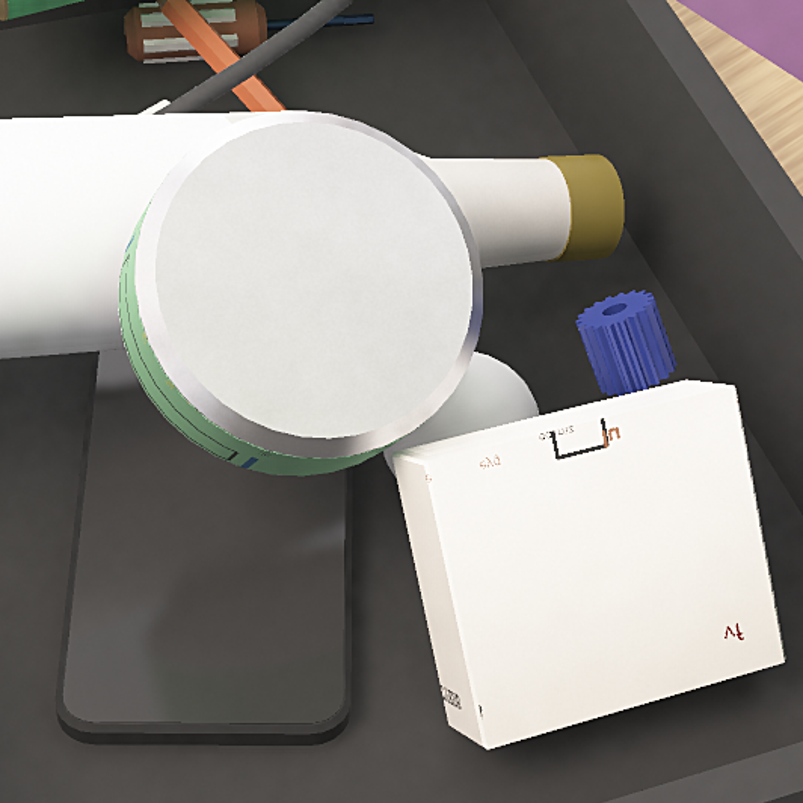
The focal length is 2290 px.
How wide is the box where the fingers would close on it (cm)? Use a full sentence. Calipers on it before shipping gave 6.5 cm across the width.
Measured across, the box comes to 6.5 cm.

